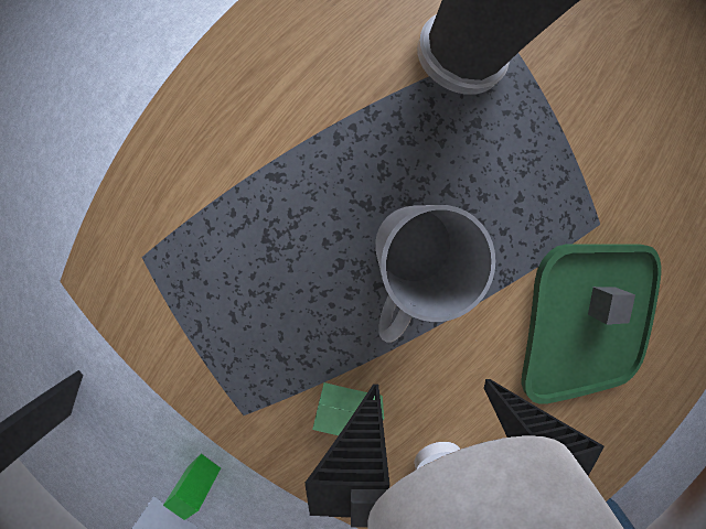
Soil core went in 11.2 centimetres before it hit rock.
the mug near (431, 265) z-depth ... 29 centimetres
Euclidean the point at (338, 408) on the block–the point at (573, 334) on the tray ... 27.1 centimetres
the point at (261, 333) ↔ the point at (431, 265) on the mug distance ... 18.2 centimetres
